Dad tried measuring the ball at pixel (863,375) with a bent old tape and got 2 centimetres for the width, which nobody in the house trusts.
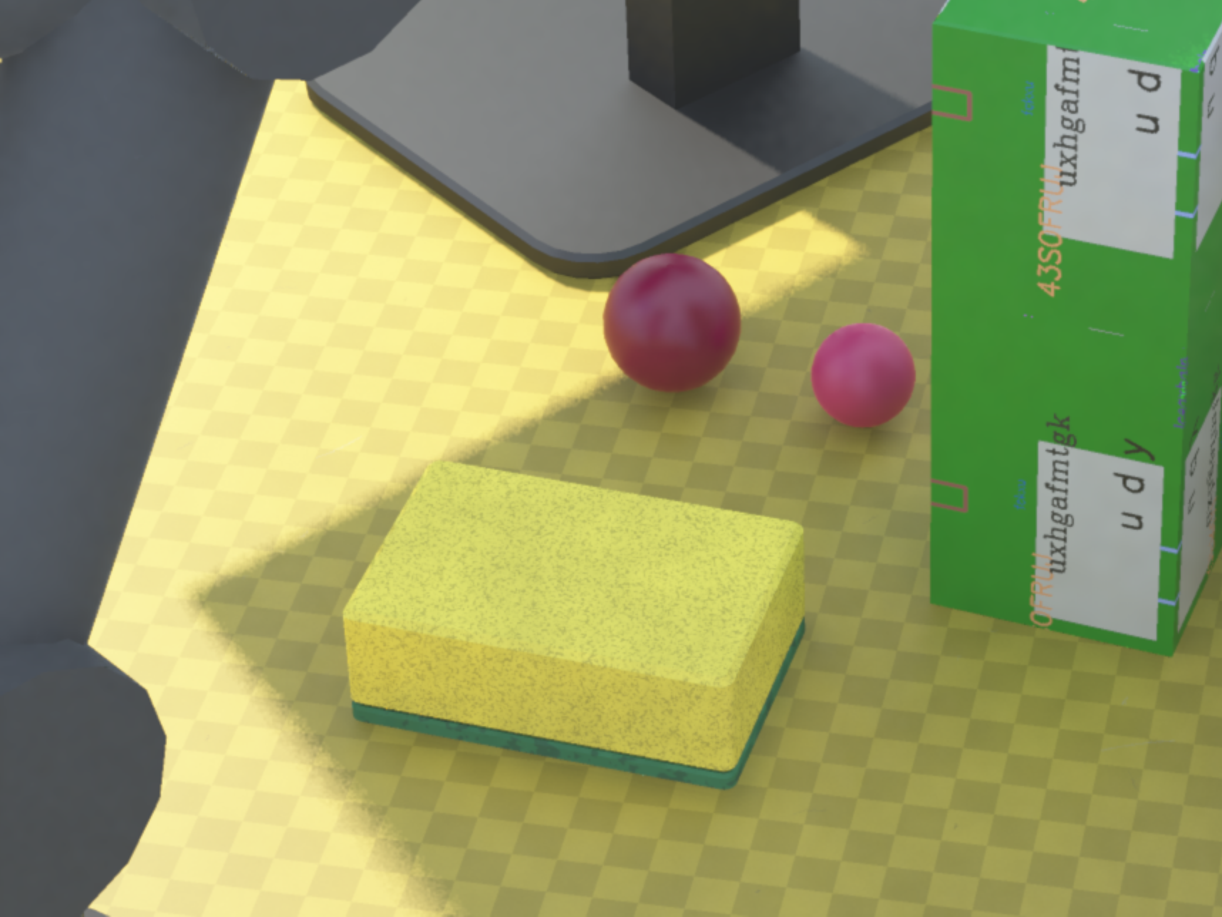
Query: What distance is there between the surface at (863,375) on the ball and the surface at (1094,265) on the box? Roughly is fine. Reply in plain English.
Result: Roughly 15 centimetres in a straight line.
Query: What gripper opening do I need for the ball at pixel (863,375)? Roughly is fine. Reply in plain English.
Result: Around 3 centimetres, I'd say.
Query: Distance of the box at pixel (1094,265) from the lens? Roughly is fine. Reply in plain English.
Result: Close to 117 centimetres.
